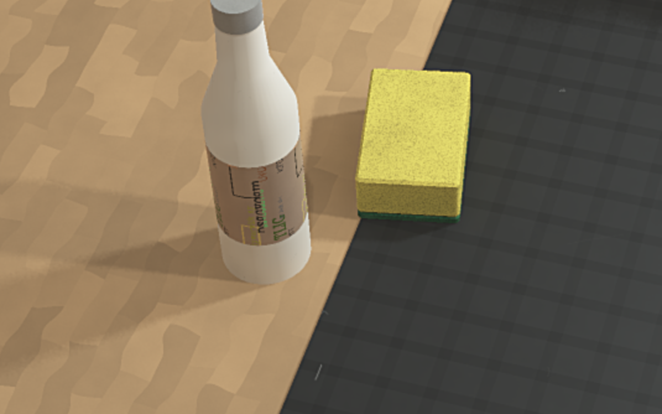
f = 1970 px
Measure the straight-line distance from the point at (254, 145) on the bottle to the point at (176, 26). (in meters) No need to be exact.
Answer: 0.3
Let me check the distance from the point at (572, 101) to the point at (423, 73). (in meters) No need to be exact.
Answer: 0.1
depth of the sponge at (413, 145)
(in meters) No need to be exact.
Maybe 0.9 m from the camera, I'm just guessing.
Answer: 1.3
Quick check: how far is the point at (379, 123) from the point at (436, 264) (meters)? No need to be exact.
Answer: 0.1
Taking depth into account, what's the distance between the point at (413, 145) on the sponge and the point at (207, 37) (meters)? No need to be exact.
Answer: 0.2
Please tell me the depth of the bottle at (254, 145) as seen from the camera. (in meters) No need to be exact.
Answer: 1.2
